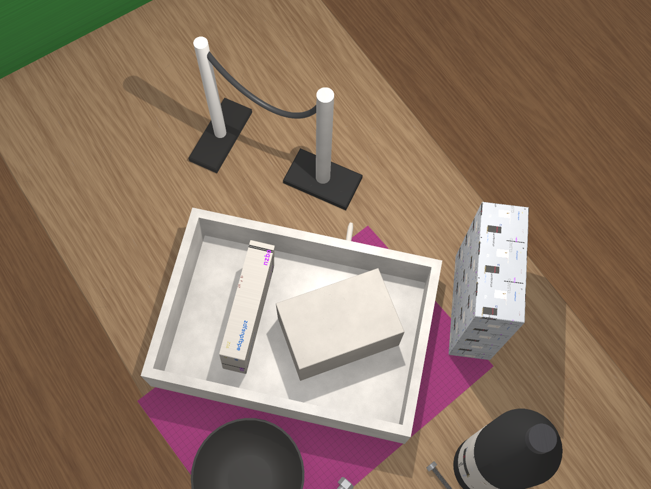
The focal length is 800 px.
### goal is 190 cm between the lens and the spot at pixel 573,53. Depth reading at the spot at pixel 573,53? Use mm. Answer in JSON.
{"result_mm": 2262}

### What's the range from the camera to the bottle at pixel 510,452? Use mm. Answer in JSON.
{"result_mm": 887}

